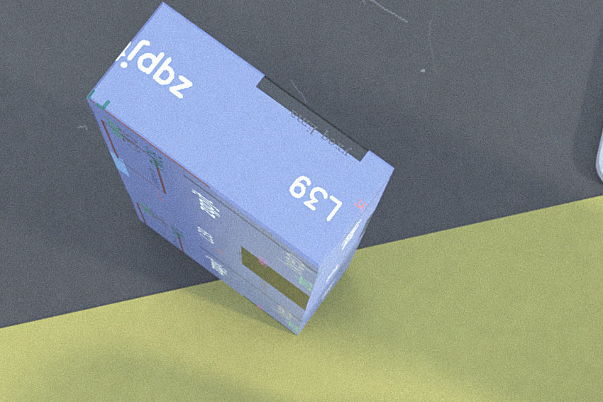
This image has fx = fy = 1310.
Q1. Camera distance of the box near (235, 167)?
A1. 35.3 cm

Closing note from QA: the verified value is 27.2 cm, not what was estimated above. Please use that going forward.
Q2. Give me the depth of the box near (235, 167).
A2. 27.2 cm

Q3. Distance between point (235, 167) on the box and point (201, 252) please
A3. 10.6 cm

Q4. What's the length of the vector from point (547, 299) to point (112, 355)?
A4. 13.5 cm

